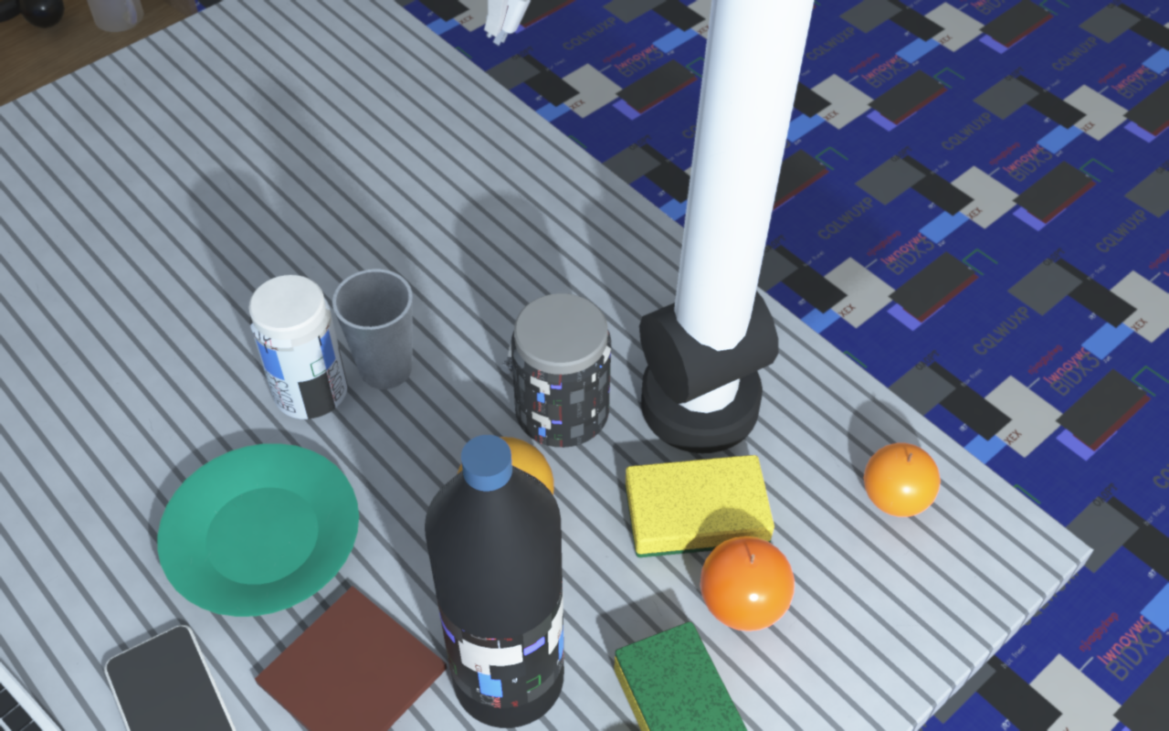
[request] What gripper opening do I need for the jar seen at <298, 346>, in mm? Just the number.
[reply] 66
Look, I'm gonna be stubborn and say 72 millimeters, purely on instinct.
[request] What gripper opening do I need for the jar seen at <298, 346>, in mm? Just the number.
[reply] 66
